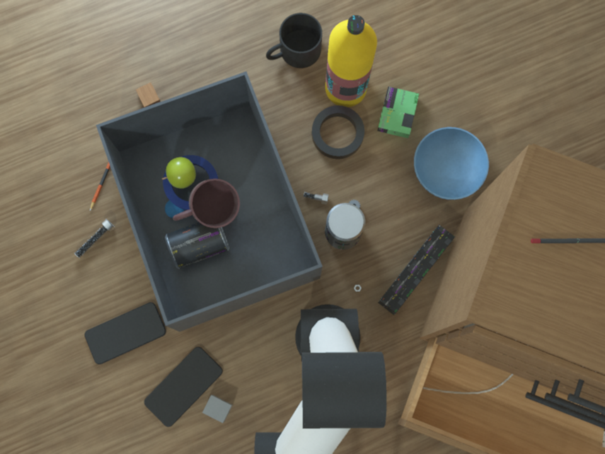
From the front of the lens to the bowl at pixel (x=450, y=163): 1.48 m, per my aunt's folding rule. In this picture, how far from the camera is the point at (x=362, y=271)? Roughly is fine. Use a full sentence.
The range from the camera to the point at (x=362, y=271) is 1.45 m.
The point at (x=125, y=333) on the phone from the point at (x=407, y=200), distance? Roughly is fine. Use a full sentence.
Measured point to point, the point at (x=125, y=333) on the phone and the point at (x=407, y=200) are 0.55 m apart.
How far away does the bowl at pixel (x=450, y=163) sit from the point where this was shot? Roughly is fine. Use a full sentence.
The distance between the lens and the bowl at pixel (x=450, y=163) is 1.48 m.
